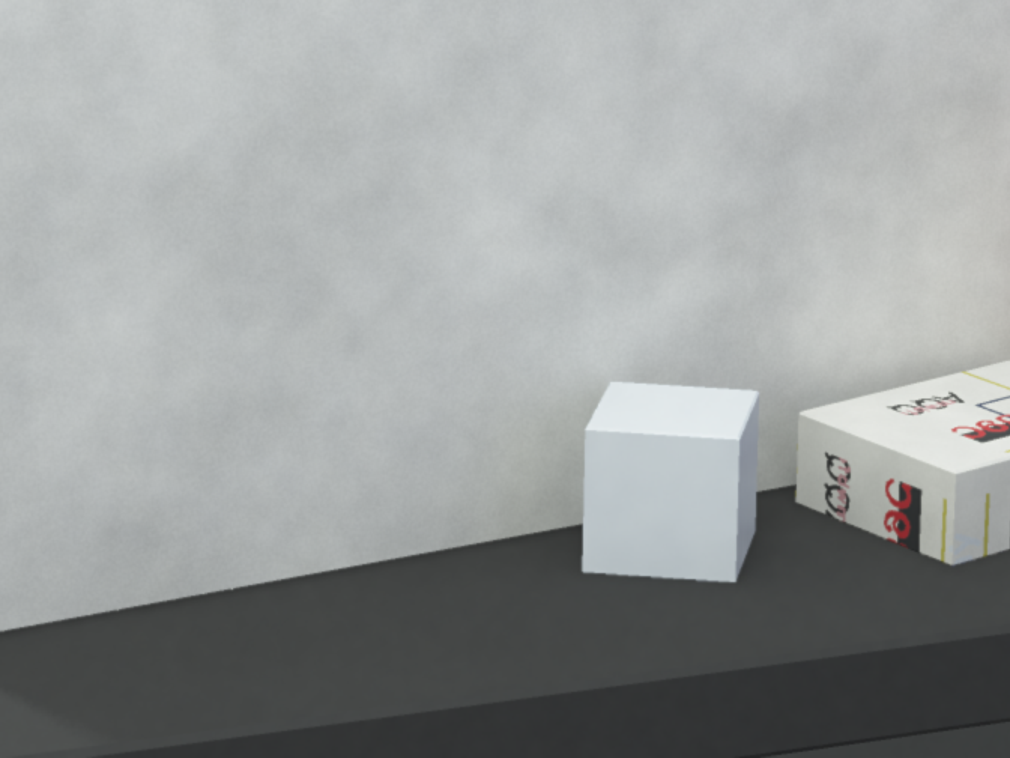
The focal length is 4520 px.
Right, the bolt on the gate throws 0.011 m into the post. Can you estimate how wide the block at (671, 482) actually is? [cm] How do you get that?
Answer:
Distance ≈ 126.1 cm
Edges: (585, 477), (755, 487)
Size in pixels = √((755 - 585)² + (487 - 477)²) = 170 px
Real size = distance · size in pixels / focal length = 126.1 · 170 / 4520 = 4.7 cm
